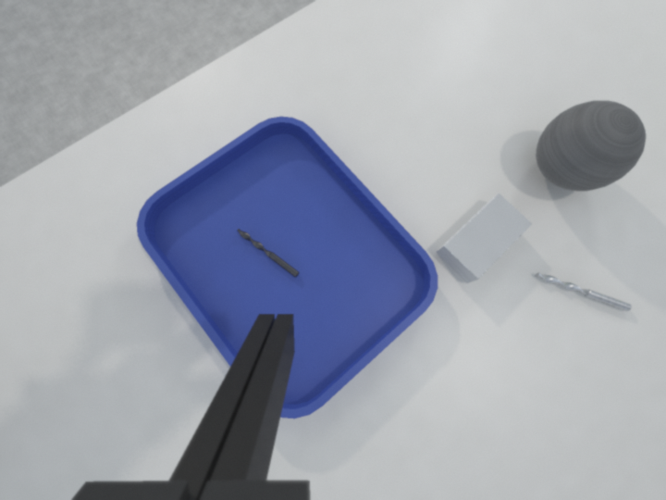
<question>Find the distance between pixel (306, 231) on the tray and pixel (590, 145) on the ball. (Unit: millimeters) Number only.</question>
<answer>201</answer>
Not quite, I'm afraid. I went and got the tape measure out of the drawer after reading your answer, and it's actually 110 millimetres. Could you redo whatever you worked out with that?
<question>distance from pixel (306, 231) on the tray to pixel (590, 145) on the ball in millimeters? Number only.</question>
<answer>110</answer>
